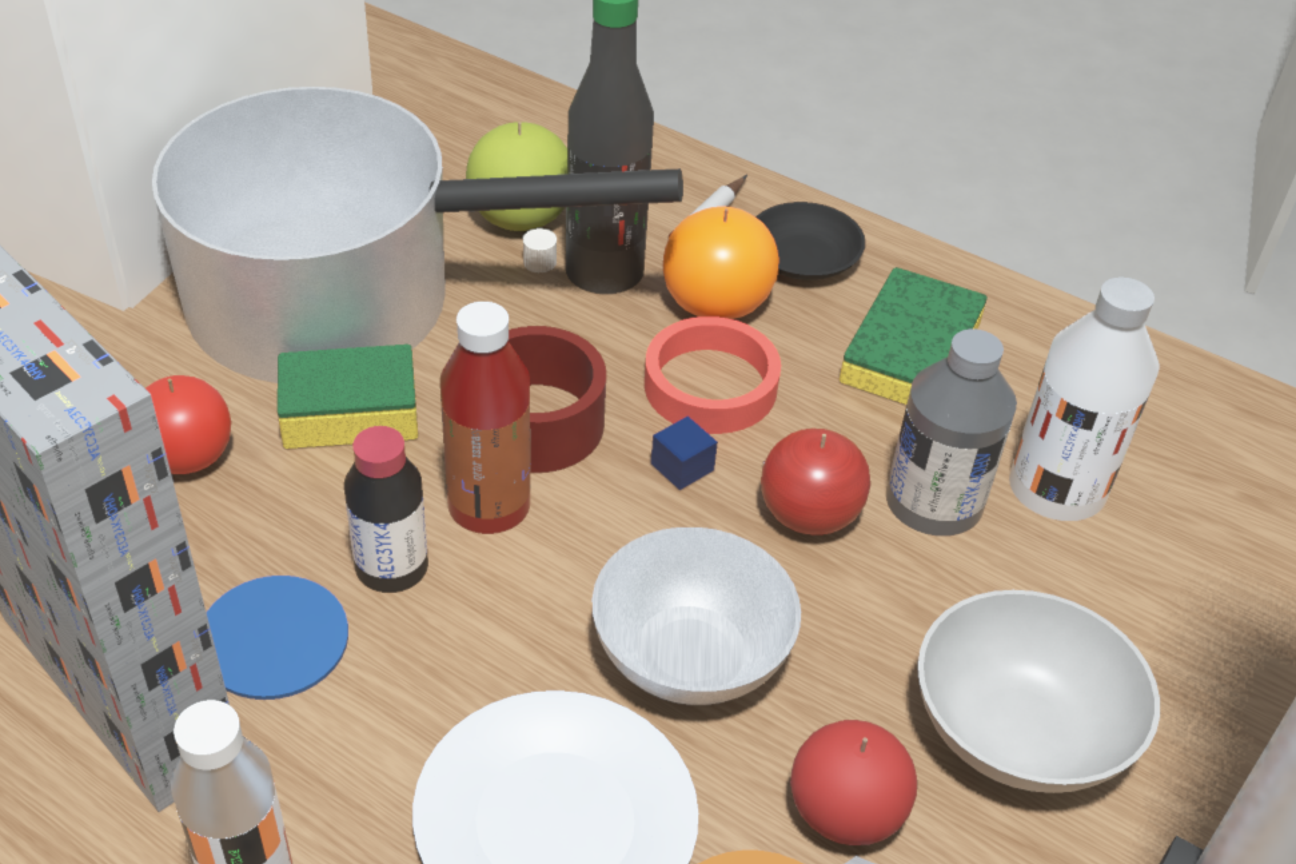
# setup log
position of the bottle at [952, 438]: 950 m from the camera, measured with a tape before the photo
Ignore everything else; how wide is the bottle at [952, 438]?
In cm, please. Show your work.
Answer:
950 m can't be right, so I'll go by the picture.
Depth ≈ 94.7 cm
Edge pixels: (903, 417), (1003, 446)
Span in pixels = √((1003 - 903)² + (446 - 417)²) = 104 px
Focal length ≈ 1550 px
Real span = depth · span in pixels / focal length = 94.7 · 104 / 1550 = 6.4 cm
